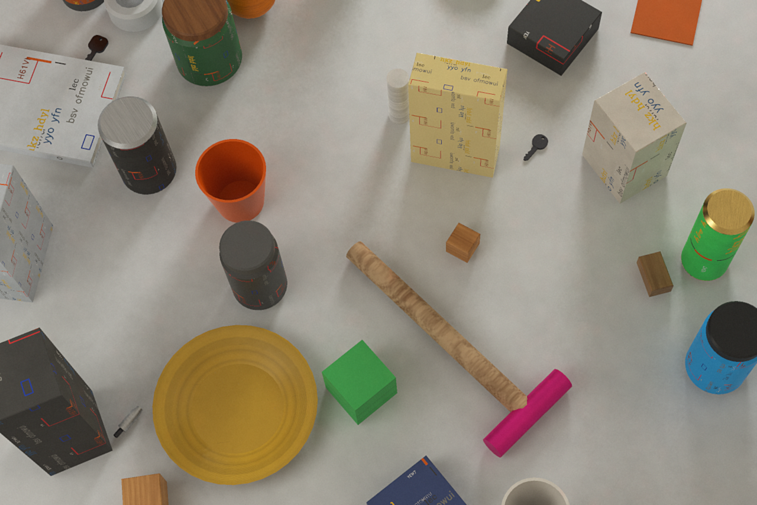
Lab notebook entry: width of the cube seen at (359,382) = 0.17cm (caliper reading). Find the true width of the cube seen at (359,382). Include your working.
0.17cm can't be right, so I'll go by the picture.
Depth ≈ 134.3 cm
Endpoints: (337, 400), (383, 363)
Apparent span = √((383 − 337)² + (400 − 363)²) = 59 px
Focal length ≈ 1270 px
True span = depth × apparent span / focal length = 134.3 × 59 / 1270 = 6.2 cm
